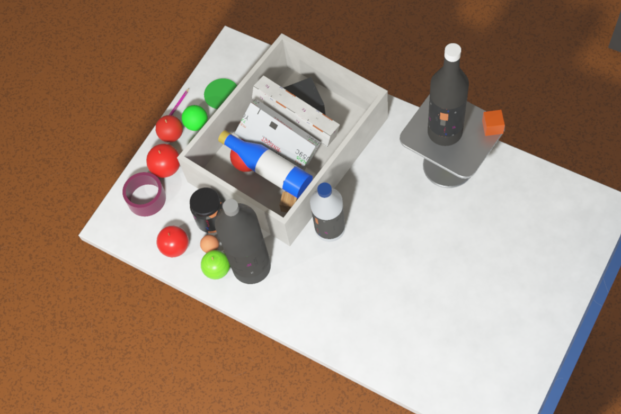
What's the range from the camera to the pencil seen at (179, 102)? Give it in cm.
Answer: 234
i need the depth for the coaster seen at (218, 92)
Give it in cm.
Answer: 235
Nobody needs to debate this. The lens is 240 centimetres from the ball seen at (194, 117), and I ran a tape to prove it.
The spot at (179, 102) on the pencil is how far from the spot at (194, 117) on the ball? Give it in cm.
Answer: 11
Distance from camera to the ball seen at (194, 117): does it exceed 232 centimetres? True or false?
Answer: True.
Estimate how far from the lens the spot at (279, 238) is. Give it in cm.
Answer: 229
